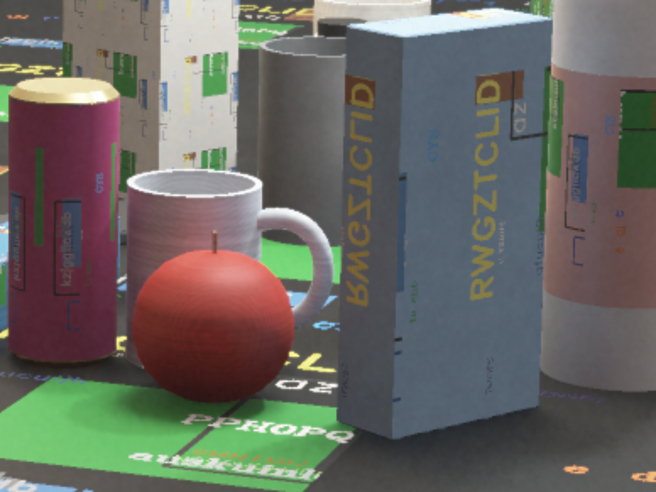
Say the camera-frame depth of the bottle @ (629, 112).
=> I'd estimate 1.44 m.
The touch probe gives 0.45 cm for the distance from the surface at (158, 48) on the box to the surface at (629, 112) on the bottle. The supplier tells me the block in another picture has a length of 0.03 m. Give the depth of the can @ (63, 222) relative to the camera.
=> Its depth is about 1.46 m.
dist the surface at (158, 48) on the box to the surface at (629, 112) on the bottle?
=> About 0.45 m, going by the photo. Is 0.45 cm a typo?
